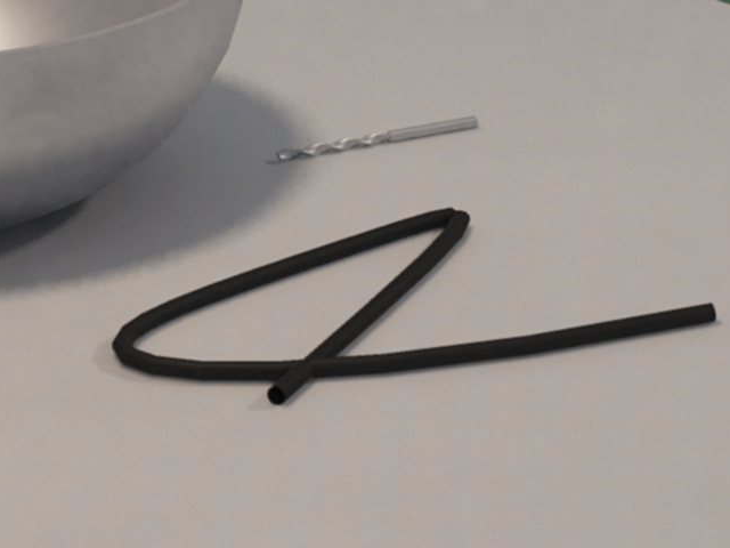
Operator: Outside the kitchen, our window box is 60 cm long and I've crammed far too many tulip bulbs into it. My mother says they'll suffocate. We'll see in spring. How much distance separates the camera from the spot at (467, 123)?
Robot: 110 cm.
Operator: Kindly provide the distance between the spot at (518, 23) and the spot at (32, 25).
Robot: 16 cm.
